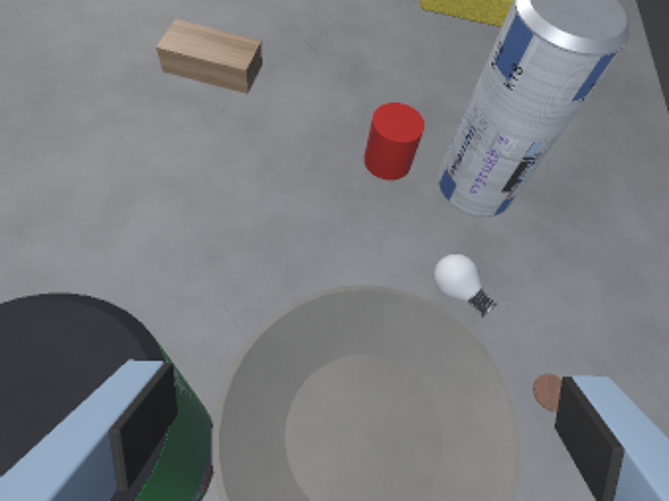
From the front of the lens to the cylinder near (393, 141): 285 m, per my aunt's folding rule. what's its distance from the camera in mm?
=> It looks closer to 285mm, so I'd double-check that 285 m.
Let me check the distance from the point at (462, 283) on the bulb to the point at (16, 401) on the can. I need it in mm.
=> Close to 202mm.
